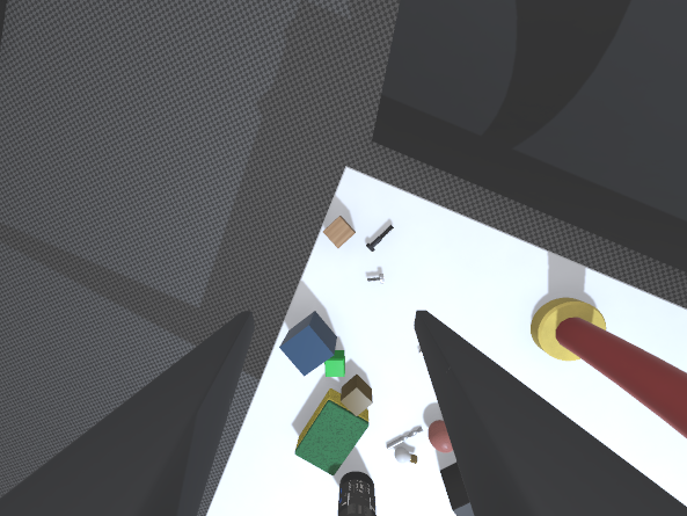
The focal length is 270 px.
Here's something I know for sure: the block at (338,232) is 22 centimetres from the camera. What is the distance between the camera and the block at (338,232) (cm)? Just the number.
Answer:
22
